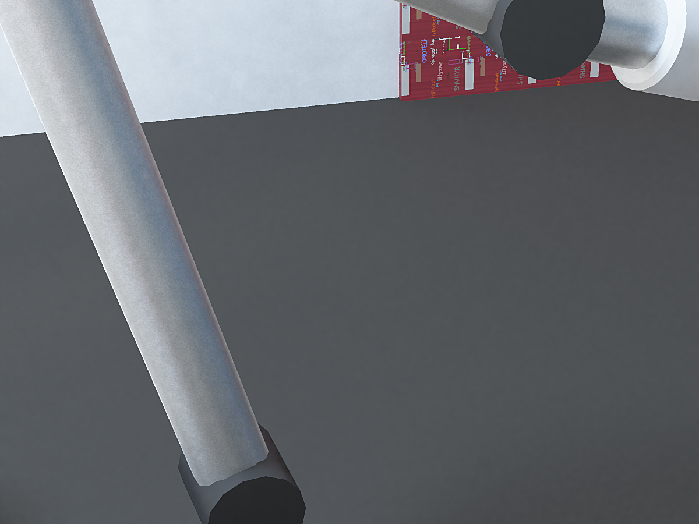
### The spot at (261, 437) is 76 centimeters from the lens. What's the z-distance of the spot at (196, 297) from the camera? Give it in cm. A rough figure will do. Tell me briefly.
70 centimeters from the camera.

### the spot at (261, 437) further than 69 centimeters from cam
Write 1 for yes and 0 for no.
1

